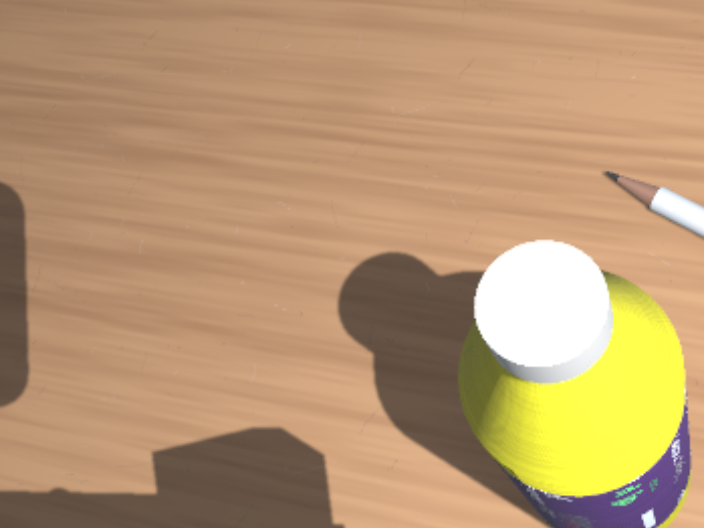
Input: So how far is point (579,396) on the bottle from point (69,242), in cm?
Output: 31.1cm
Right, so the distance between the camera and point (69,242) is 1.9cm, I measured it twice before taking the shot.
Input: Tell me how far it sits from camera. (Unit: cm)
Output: Roughly 49.6cm. The 1.9cm figure must have the wrong number or unit.
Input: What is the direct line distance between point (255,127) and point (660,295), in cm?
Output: 19.9cm
